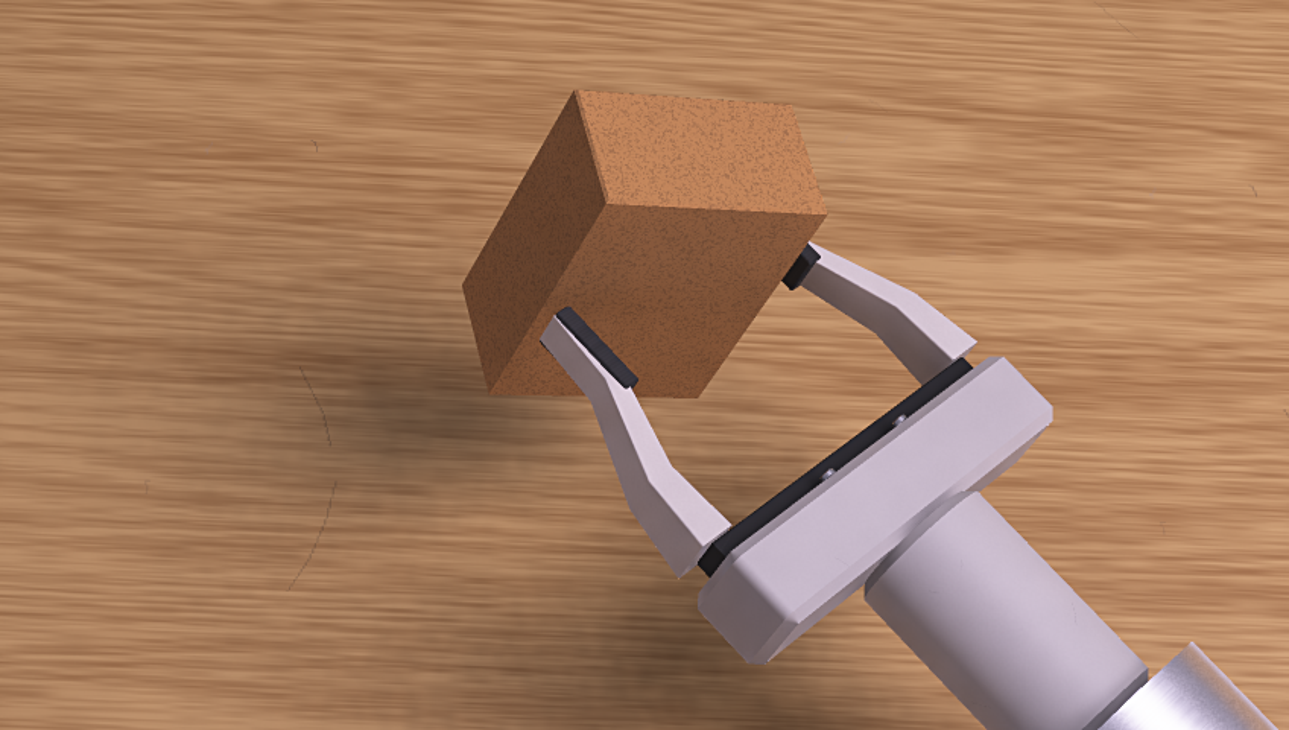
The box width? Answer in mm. Approx. 94 mm
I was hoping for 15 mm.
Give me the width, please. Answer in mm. Approx. 94 mm
